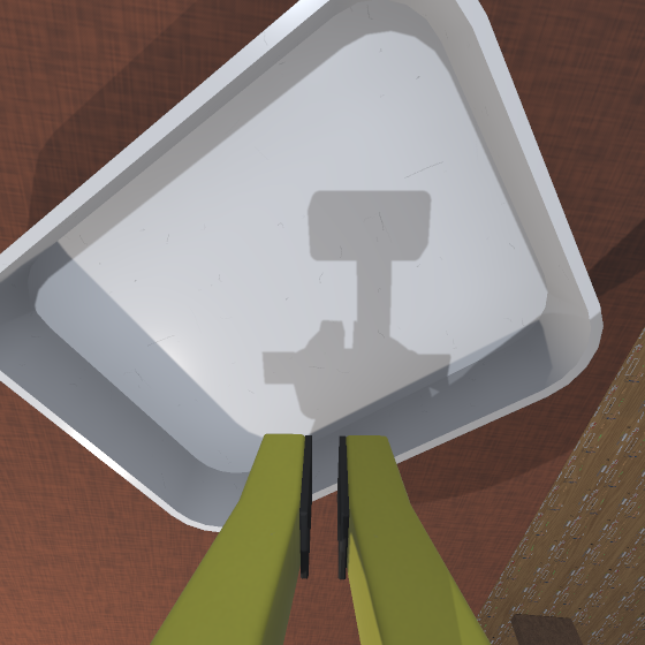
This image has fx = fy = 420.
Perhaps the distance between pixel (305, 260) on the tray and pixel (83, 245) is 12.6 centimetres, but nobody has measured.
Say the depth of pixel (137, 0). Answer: 15 centimetres
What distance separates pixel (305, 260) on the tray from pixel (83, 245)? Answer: 10.1 centimetres
